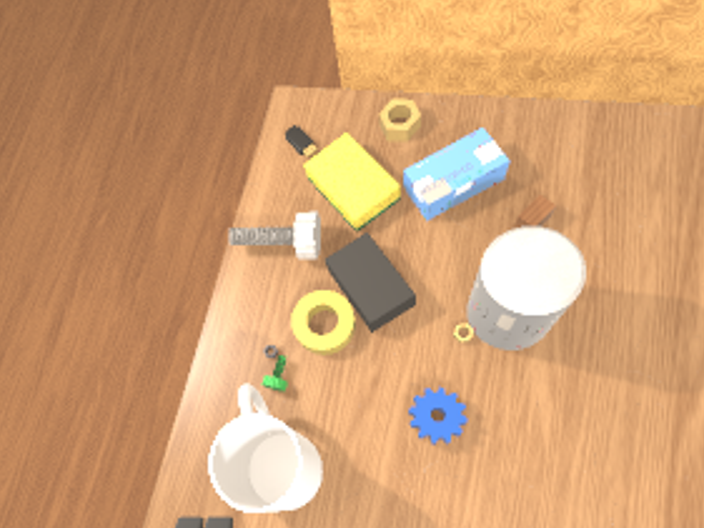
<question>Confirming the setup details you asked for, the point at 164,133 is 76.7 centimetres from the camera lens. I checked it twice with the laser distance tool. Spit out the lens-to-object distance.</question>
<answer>76.7 centimetres</answer>
